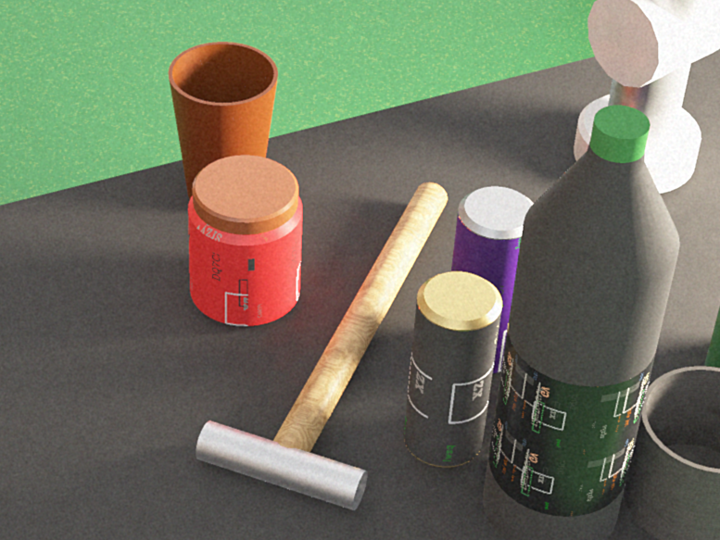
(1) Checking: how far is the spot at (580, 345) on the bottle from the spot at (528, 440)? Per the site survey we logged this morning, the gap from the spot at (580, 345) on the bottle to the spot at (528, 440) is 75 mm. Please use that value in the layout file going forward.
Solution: 75 mm.
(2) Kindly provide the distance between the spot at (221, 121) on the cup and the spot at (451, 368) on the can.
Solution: 239 mm.
